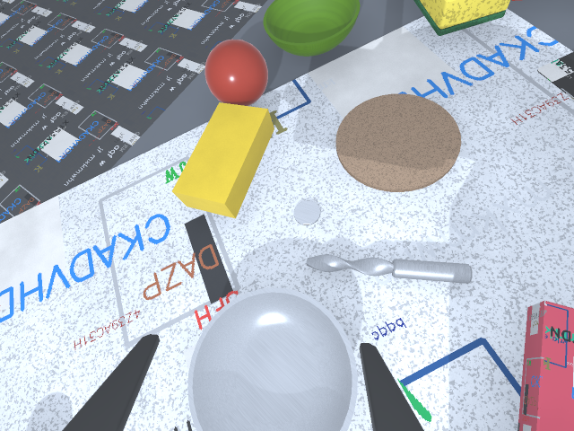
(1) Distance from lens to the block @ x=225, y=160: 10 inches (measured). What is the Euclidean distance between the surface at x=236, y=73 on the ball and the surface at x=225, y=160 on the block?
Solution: Approx. 2.9 inches.
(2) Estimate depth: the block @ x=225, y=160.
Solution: 10 inches.
